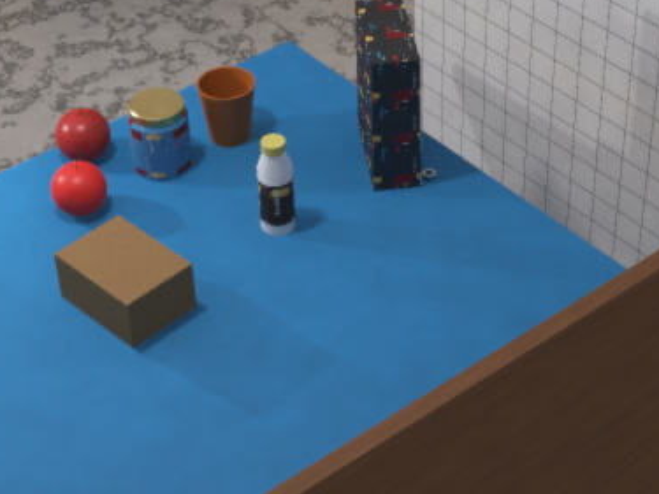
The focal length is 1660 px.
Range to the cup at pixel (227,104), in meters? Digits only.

2.18

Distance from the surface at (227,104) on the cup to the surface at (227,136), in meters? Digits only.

0.06

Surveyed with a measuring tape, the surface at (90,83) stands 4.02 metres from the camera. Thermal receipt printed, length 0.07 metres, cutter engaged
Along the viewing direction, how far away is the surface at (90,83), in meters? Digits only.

4.02

